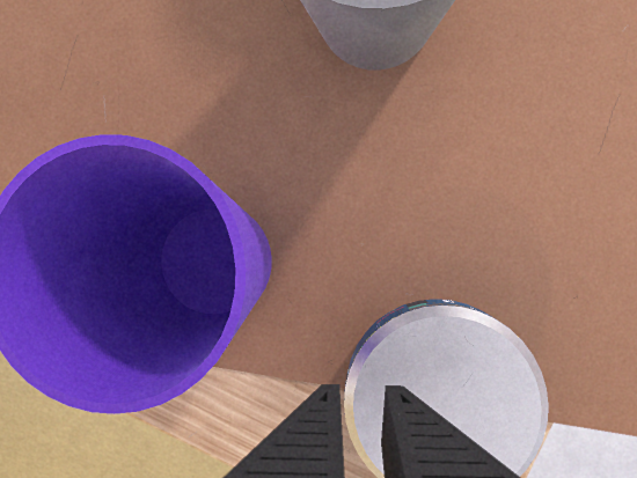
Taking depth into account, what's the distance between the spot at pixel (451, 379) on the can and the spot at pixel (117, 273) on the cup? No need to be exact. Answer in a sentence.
The direct distance between the spot at pixel (451, 379) on the can and the spot at pixel (117, 273) on the cup works out to 15 centimetres.
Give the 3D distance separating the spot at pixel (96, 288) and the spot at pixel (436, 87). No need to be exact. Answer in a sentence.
From the spot at pixel (96, 288) to the spot at pixel (436, 87) it is 18 centimetres.
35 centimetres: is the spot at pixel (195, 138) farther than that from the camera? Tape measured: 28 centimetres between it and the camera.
No.
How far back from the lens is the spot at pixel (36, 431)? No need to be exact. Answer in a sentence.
The camera is separated from the spot at pixel (36, 431) by 73 centimetres.
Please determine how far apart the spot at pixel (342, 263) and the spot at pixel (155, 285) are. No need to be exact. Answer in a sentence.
The vector from the spot at pixel (342, 263) to the spot at pixel (155, 285) has a length of 9 centimetres.
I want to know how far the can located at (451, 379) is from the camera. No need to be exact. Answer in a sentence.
In camera coordinates, the can located at (451, 379) has a depth of 23 centimetres.
